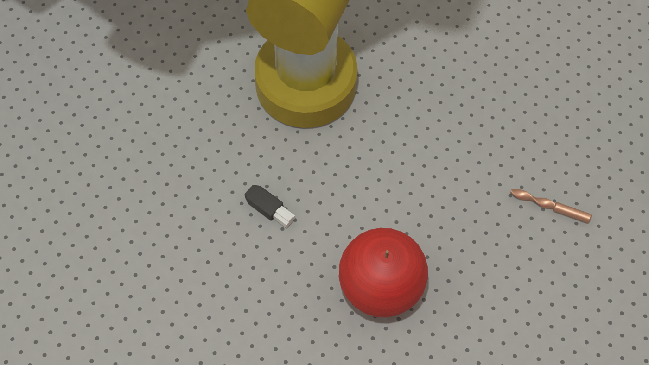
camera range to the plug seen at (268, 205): 87 cm.
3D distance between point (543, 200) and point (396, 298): 18 cm.
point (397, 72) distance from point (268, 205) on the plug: 19 cm.
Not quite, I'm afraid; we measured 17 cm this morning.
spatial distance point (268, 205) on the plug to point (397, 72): 17 cm.
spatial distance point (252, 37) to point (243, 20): 2 cm.
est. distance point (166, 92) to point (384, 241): 24 cm.
